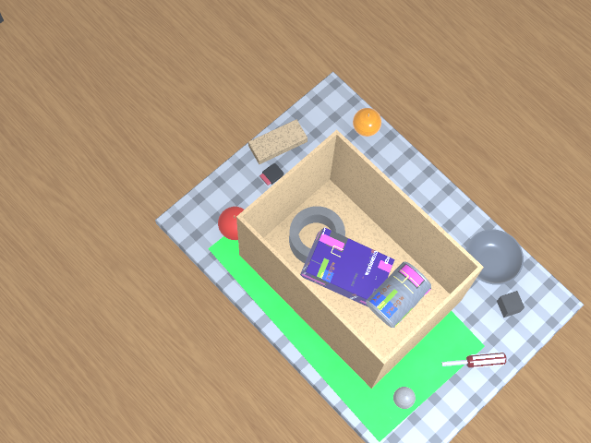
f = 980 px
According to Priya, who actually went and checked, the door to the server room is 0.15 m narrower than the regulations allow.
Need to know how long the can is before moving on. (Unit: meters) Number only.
0.11

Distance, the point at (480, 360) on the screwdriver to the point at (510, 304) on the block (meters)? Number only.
0.13

